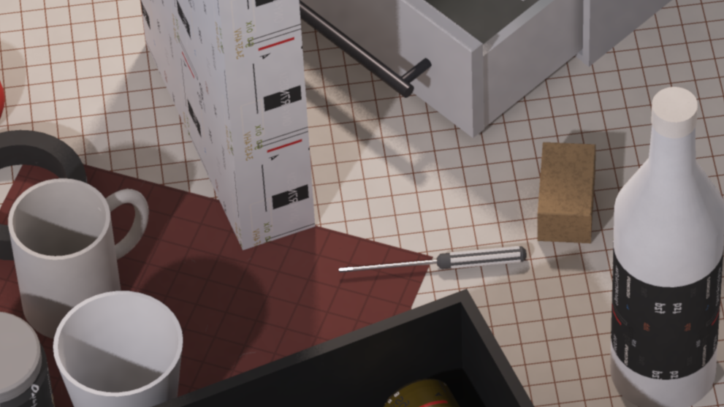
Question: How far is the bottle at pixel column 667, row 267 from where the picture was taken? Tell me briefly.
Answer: Somewhere near 269 cm.

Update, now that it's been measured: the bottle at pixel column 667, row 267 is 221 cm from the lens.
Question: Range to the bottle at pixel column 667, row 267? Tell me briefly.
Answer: It's 221 cm away.

